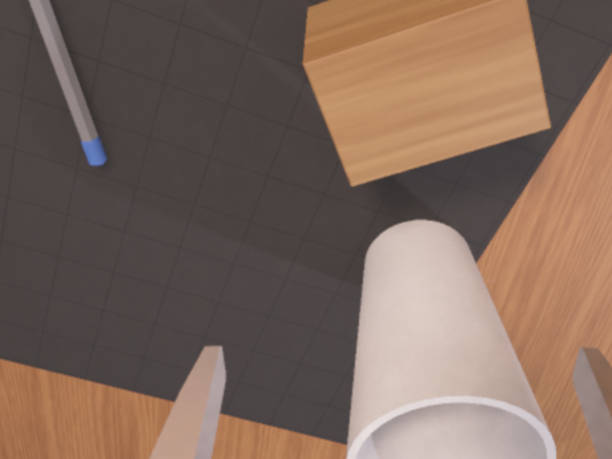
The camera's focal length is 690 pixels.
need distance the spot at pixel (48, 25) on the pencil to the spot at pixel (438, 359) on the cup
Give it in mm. 187 millimetres
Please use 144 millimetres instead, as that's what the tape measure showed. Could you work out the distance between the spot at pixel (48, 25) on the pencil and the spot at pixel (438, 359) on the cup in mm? 144 millimetres
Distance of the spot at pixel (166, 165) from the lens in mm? 234 millimetres
